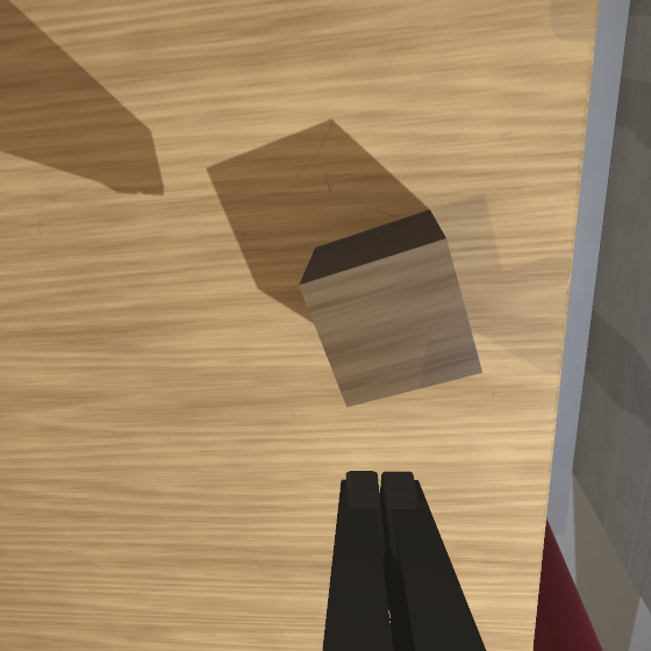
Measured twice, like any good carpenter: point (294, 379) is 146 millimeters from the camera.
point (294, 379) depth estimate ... 146 millimeters
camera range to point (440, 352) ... 104 millimeters
